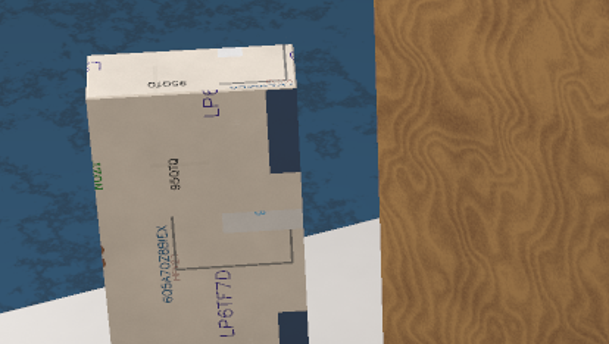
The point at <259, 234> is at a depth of 1241 mm.
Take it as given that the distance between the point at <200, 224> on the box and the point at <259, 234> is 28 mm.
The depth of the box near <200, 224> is 1225 mm.
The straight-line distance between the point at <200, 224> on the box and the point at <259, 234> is 28 mm.
